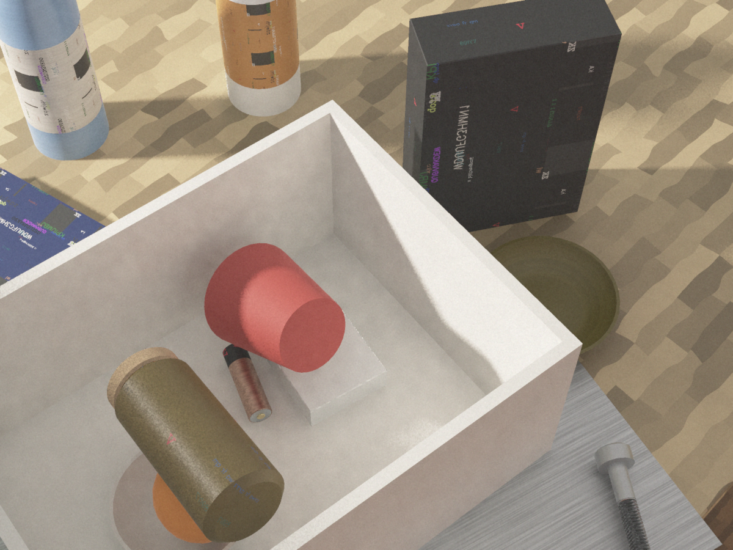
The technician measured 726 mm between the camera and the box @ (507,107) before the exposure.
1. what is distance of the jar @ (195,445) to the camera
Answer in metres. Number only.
0.602
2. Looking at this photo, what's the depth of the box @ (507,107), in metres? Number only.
0.726
